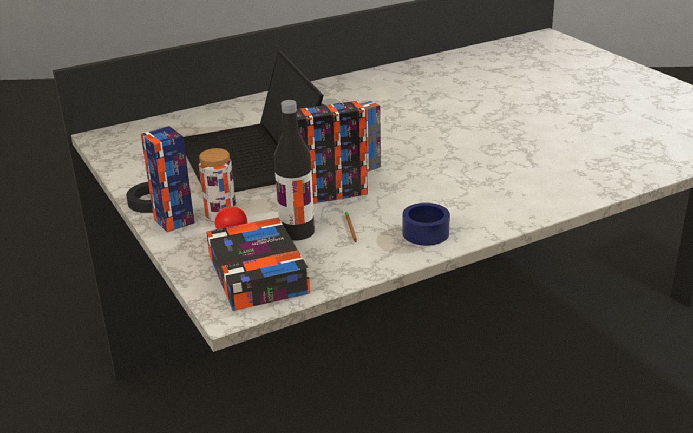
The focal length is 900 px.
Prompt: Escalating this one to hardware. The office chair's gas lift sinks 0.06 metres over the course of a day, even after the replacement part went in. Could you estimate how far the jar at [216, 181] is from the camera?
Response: Around 1.93 metres.

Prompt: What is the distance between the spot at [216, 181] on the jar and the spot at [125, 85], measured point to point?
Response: Around 0.67 metres.

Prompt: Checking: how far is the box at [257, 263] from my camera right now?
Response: Around 1.73 metres.

